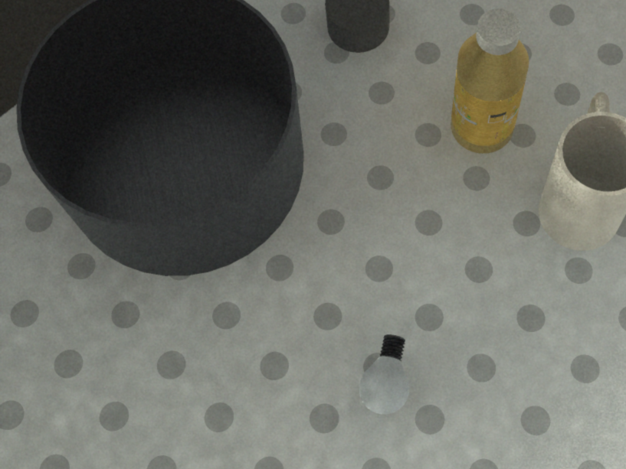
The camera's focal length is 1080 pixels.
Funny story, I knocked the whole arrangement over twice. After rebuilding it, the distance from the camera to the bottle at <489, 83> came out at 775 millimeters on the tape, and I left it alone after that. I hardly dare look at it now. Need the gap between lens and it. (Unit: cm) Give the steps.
Depth ≈ 77.5 cm (your figure)
So the depth is 77.5 cm.
